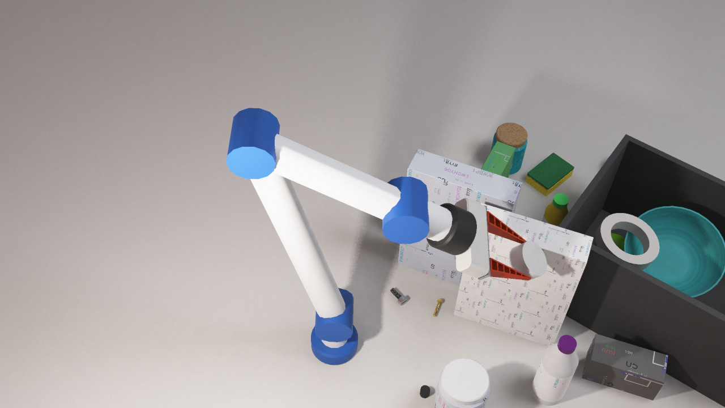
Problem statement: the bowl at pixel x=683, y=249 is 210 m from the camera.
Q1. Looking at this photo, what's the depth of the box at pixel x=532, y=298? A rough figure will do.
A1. 1.5 m

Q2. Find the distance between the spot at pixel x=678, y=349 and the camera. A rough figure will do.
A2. 1.5 m

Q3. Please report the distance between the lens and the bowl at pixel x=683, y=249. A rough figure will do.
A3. It looks closer to 1.6 m, so I'd double-check that 210 m.

